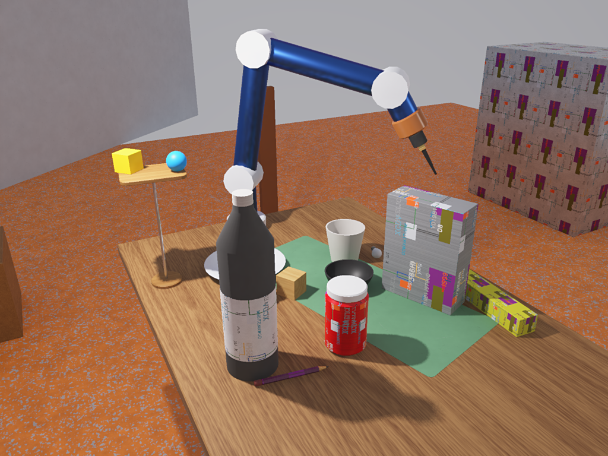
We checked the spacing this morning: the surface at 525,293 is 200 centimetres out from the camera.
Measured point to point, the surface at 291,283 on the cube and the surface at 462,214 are 28 centimetres apart.
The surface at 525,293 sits 200 centimetres from the camera.
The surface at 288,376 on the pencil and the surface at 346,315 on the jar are 11 centimetres apart.
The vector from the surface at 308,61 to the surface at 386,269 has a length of 37 centimetres.
